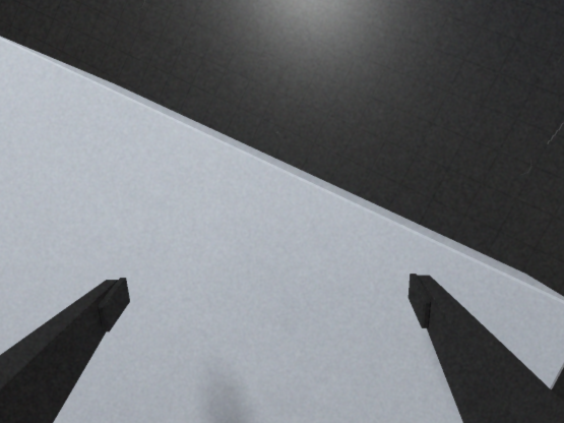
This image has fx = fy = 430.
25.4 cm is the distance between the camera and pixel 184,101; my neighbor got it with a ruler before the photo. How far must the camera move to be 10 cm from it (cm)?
15.4

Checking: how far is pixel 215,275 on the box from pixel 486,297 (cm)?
8.7

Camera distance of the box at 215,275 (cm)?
15.1

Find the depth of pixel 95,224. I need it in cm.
16.8

